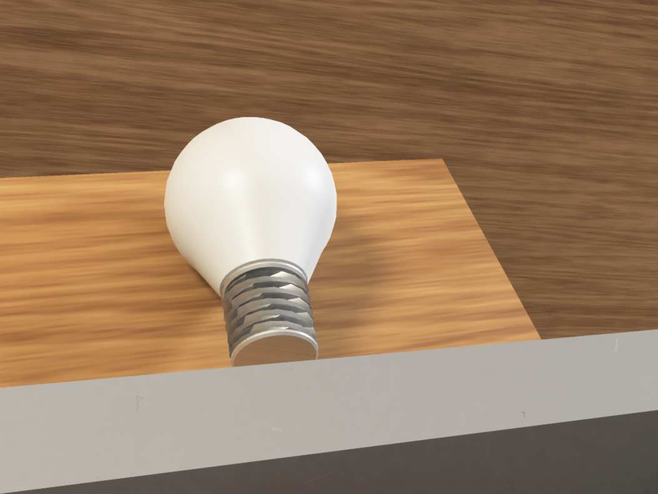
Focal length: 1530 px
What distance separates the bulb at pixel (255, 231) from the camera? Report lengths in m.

0.287 m

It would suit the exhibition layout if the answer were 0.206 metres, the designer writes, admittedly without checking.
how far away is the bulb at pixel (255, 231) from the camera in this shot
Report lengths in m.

0.287 m

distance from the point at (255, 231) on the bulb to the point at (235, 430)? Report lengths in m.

0.097 m

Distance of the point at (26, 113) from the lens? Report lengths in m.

0.687 m

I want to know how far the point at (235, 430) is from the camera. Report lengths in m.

0.194 m

